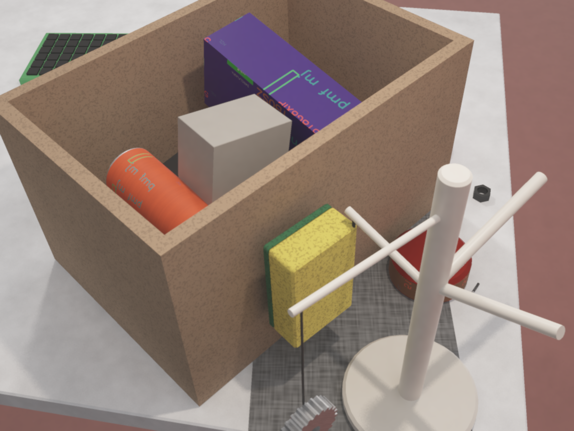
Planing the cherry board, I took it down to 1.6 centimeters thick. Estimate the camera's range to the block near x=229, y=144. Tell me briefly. Looks like 56.4 centimeters.
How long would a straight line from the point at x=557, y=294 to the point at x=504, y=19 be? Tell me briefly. 145.2 centimeters
